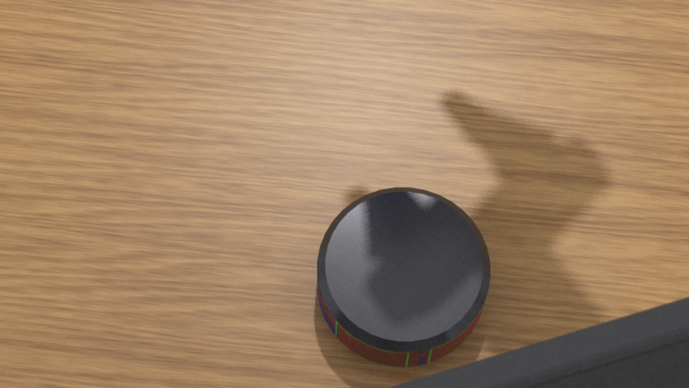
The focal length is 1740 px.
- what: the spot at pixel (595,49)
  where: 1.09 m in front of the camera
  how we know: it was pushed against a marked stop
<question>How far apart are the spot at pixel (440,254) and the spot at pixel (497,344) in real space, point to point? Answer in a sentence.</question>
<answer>It comes to 0.07 m.</answer>
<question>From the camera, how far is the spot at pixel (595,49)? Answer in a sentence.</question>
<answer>The depth is 1.09 m.</answer>
